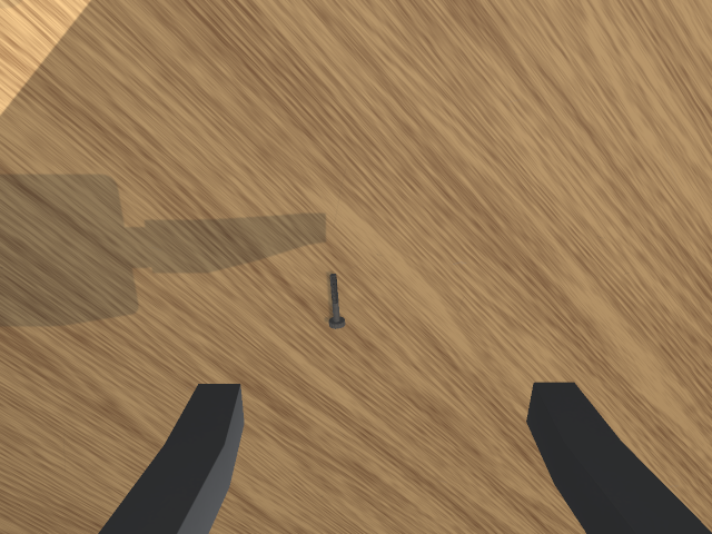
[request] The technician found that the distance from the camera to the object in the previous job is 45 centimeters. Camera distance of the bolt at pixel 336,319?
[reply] 24.1 centimeters
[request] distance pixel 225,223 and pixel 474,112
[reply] 10.8 centimeters
